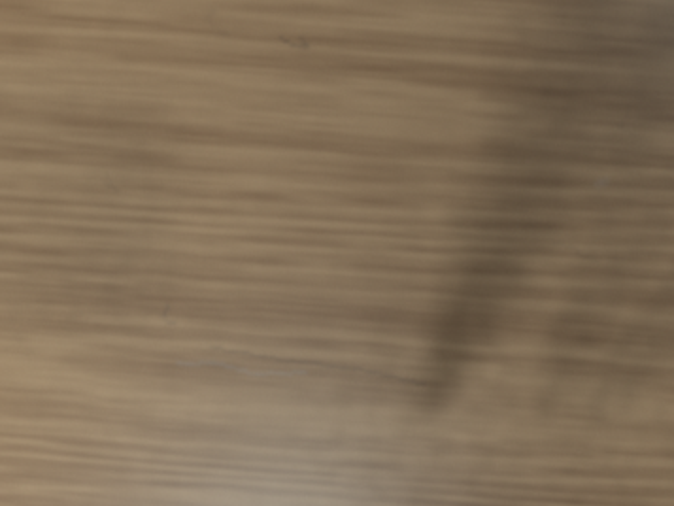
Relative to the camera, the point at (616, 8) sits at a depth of 12.4 centimeters.
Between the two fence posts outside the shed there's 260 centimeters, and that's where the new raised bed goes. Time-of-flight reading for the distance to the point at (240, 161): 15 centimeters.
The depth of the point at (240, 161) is 15 centimeters.
